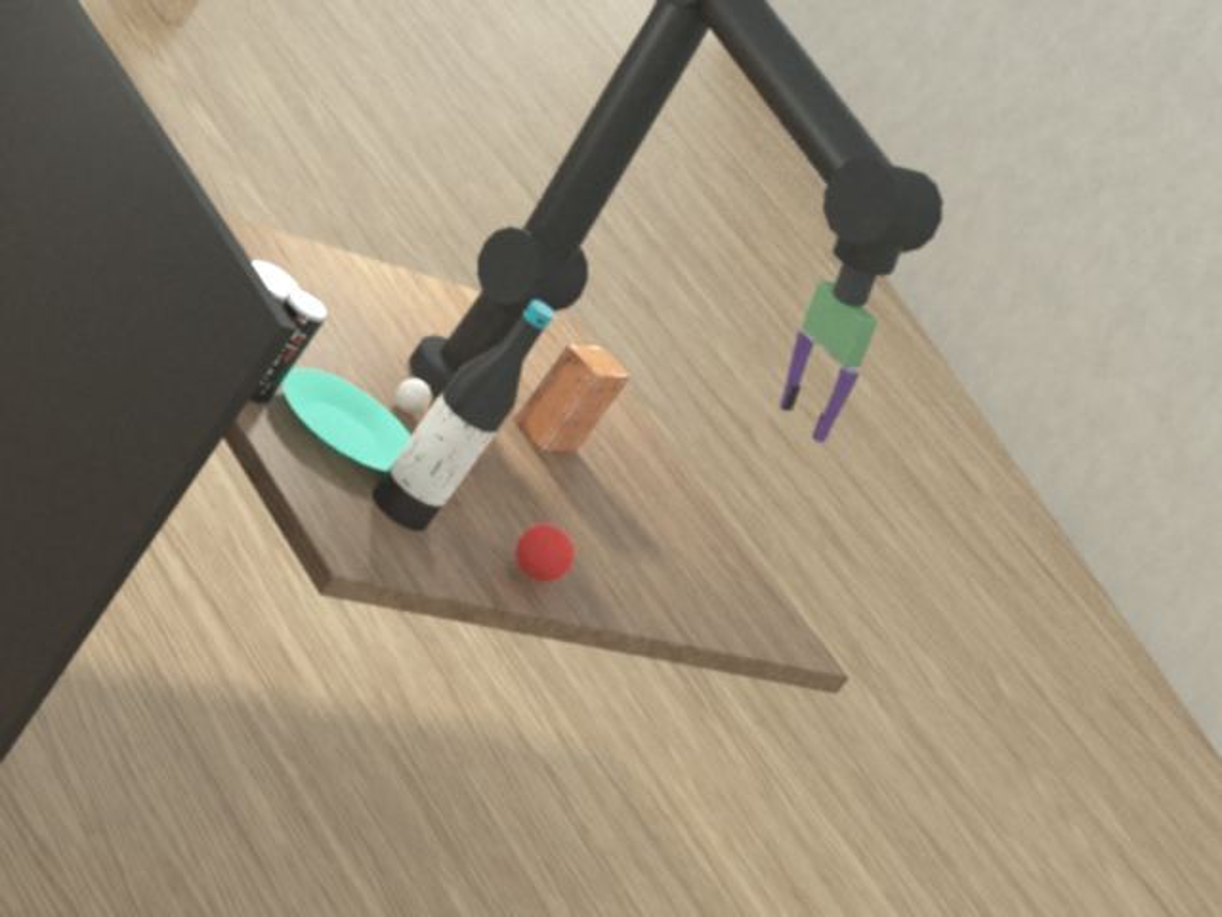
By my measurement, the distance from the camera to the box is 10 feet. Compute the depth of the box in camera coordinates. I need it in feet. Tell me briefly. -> The distance from the camera to the box is 10 feet.
